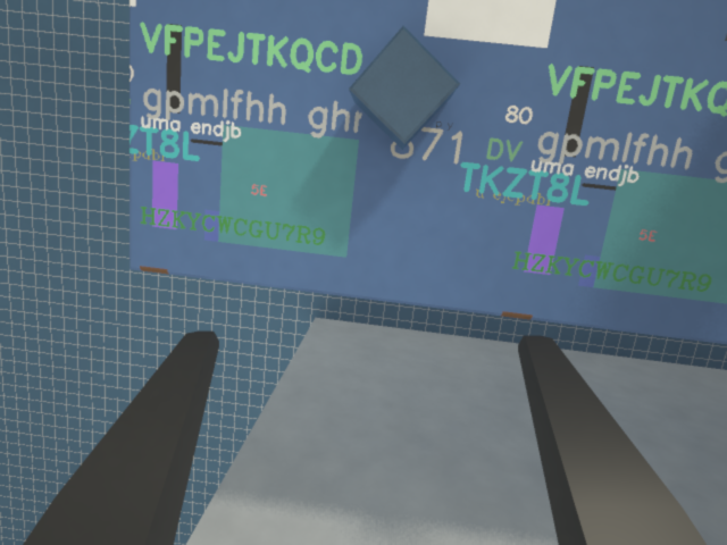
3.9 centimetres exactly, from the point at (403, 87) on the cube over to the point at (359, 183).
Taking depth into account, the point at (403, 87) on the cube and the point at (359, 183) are 3.9 centimetres apart.
